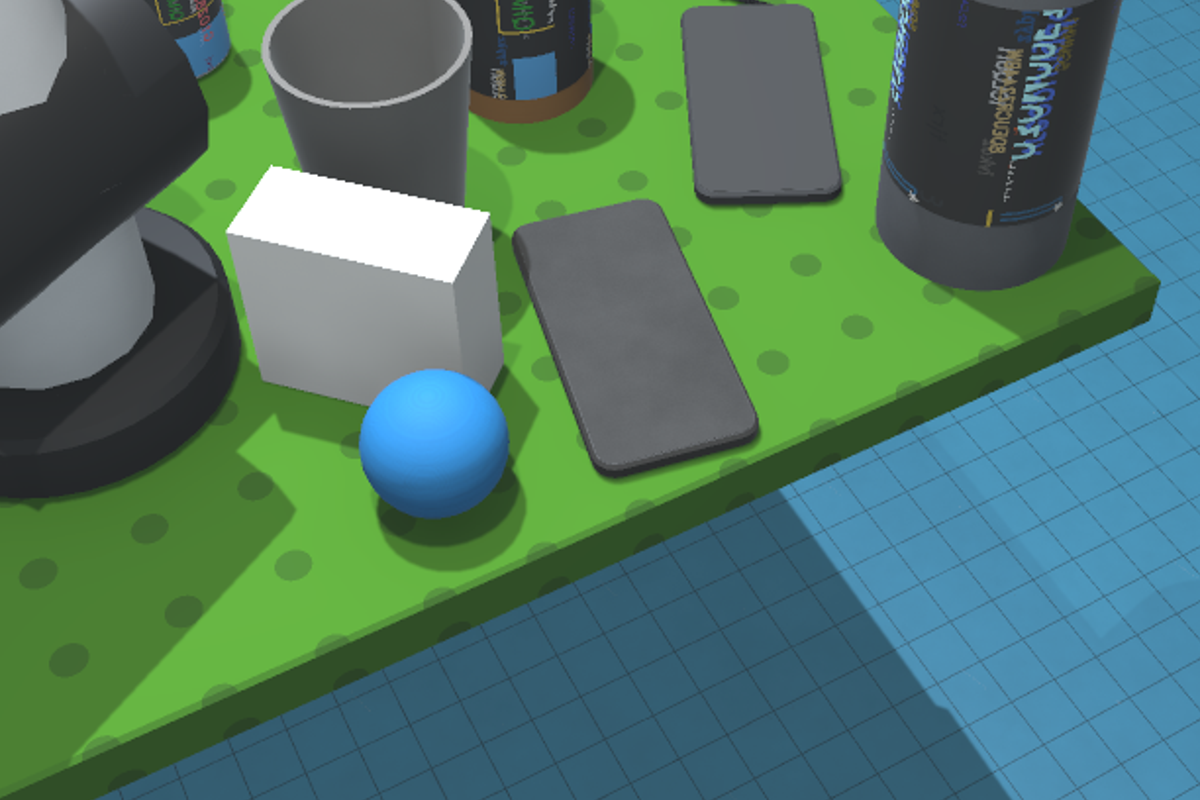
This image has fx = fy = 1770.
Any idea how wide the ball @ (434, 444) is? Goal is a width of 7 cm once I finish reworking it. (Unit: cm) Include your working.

Depth ≈ 66.2 cm
Opposite edges: (359, 443), (508, 443)
Apparent size = 508 − 359 = 149 px
Real size = depth × apparent size ÷ focal length = 66.2 × 149 ÷ 1770 = 5.6 cm
